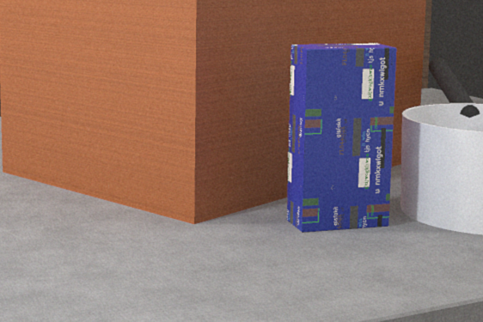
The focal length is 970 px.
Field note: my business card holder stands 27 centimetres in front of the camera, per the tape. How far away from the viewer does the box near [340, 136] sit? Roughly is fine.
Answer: Roughly 87 centimetres
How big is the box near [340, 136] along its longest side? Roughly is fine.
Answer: Roughly 17 centimetres
